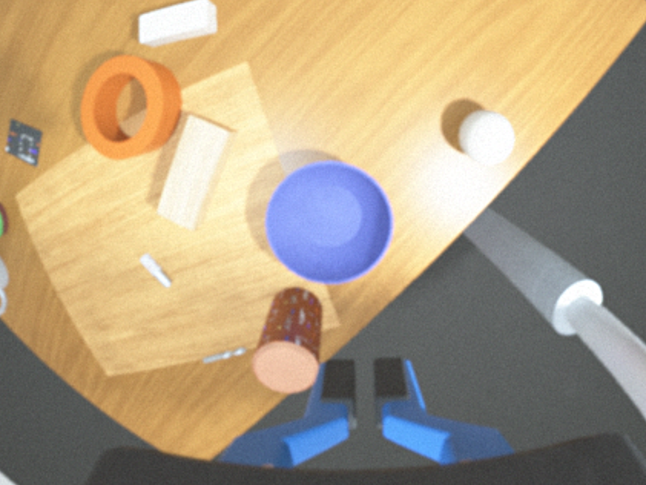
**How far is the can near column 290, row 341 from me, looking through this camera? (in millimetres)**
320 mm.

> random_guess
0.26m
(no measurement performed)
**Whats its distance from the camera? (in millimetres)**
320 mm.

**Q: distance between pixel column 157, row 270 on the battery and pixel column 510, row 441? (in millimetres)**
1761 mm.

